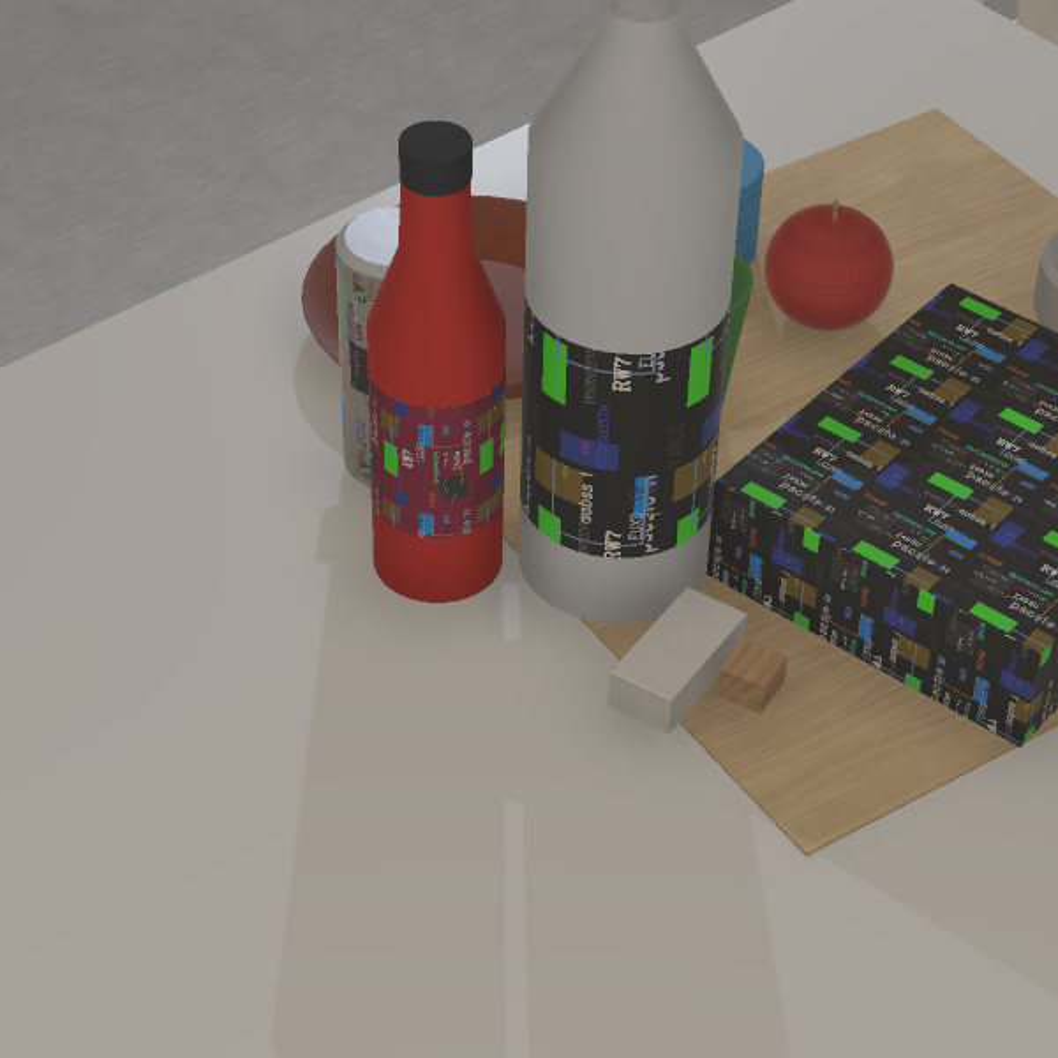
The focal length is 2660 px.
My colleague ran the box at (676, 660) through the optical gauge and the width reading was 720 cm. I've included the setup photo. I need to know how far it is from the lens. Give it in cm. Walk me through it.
720 cm can't be right, so I'll go by the picture.
True size ~ 3.6 cm
Edge pixels: (646, 632), (709, 686)
Size in the image = sqrt((709 - 646)**2 + (686 - 632)**2) = 83 px
Distance = focal length * true size / size in the image = 2660 * 3.6 / 83 = 115.4 cm
